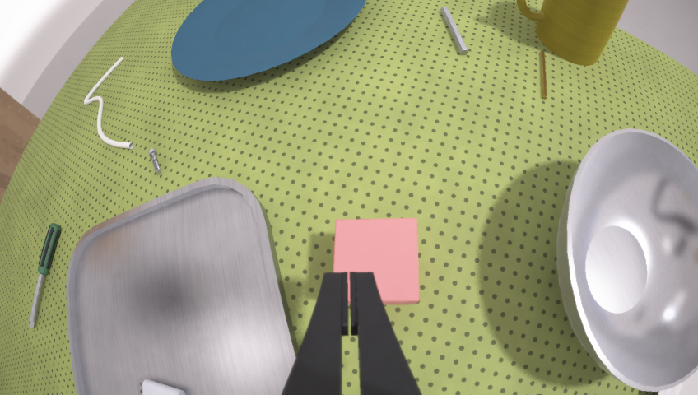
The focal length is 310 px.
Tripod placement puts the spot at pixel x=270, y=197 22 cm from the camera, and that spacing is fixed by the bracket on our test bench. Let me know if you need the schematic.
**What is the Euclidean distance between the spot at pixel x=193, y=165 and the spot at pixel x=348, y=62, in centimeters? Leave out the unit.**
16.2

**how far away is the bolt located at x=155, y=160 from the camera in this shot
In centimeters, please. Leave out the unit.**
24.6

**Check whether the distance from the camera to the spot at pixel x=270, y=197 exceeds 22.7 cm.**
No

